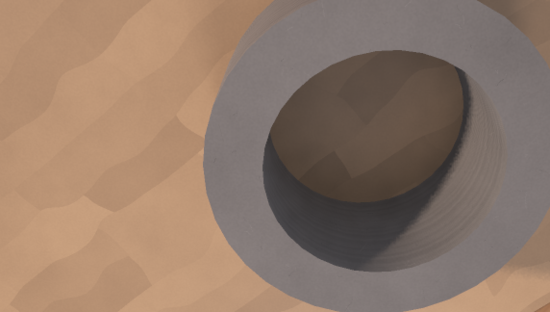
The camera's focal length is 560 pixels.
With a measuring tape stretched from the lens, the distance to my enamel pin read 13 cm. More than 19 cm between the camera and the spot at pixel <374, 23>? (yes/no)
no
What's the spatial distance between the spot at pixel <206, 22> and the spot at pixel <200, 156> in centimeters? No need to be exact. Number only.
5
